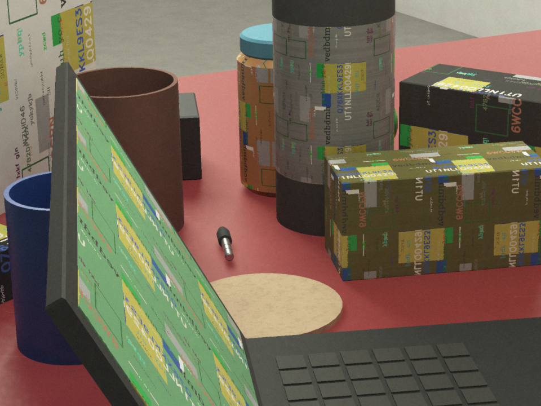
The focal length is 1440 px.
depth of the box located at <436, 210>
38 inches
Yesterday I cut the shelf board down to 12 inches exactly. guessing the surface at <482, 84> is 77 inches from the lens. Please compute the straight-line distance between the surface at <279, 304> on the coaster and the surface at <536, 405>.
8 inches
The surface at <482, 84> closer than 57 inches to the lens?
yes
